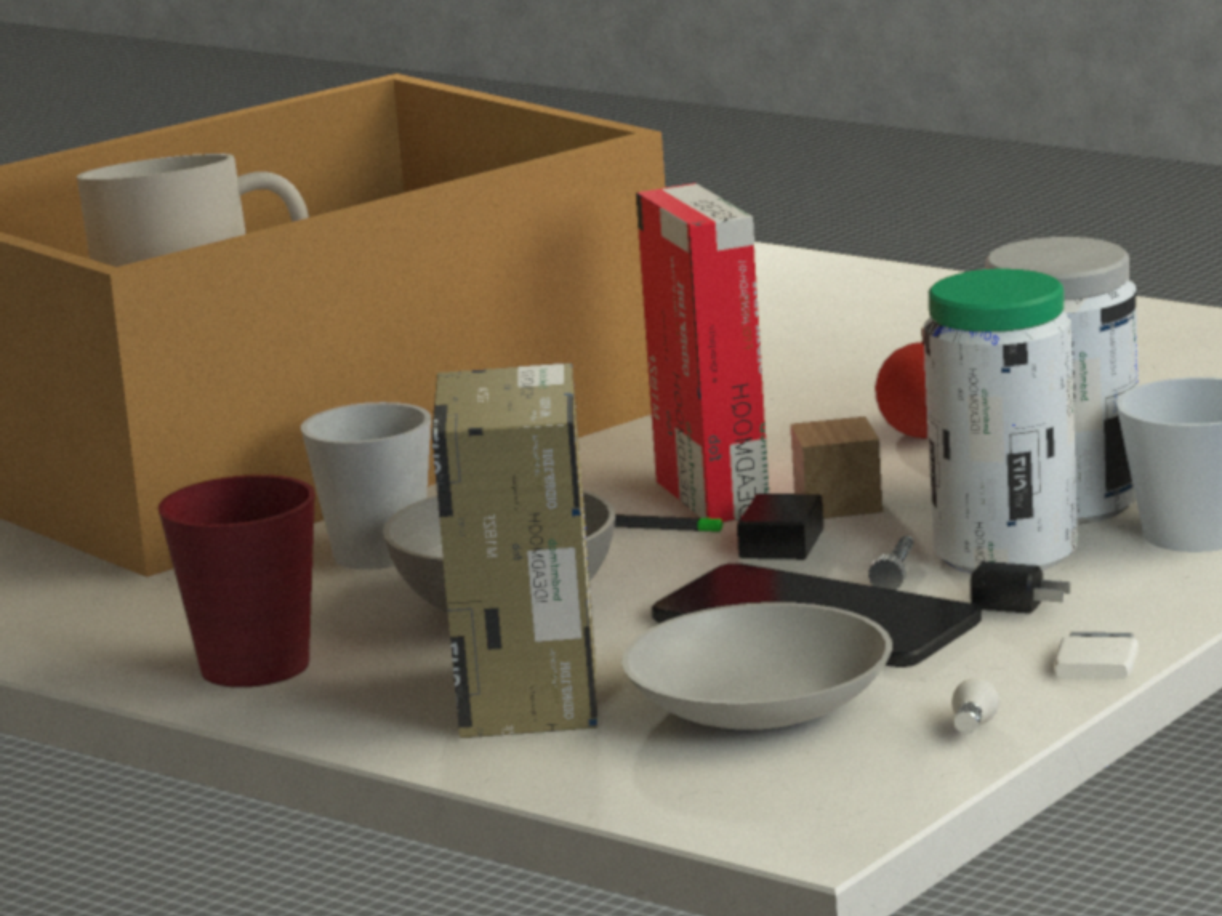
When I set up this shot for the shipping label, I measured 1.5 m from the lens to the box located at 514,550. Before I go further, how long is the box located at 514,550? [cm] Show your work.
Depth ≈ 150.0 cm (from the question)
Opposite edges: (499, 369), (528, 732)
Size in the image = √((528 − 499)² + (732 − 369)²) = 364 px
Focal length ≈ 3750 px
Real size = depth × size in the image ÷ focal length = 150.0 × 364 ÷ 3750 = 14.6 cm
